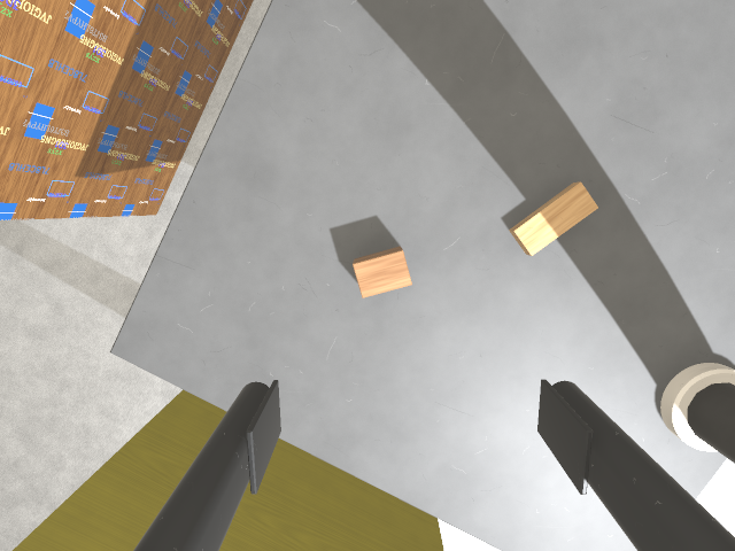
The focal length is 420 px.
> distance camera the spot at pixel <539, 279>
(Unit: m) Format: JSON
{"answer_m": 0.421}
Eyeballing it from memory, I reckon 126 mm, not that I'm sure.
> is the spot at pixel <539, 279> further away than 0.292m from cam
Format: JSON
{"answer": true}
